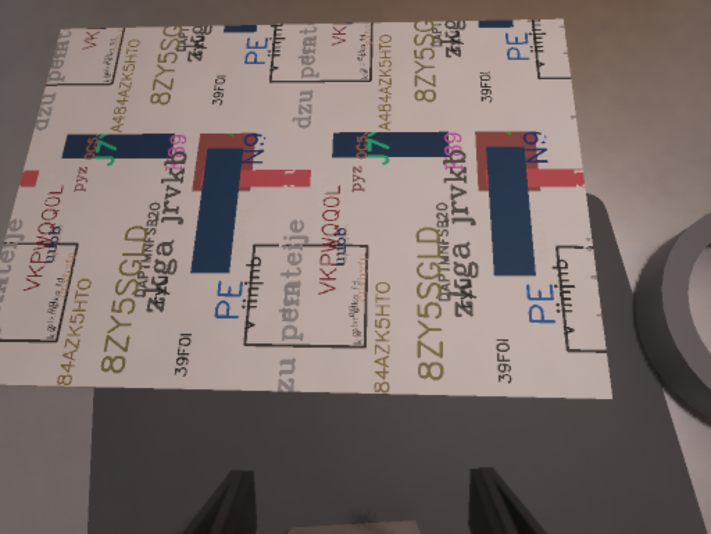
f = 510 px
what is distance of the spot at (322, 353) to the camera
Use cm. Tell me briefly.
Looks like 23.7 cm.
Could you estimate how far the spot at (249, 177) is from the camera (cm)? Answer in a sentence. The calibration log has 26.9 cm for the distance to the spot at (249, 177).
The answer is 26.9 cm.
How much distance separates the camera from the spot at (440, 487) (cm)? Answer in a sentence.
The depth is 21.6 cm.
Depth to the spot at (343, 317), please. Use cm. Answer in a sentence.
That's 24.2 cm.
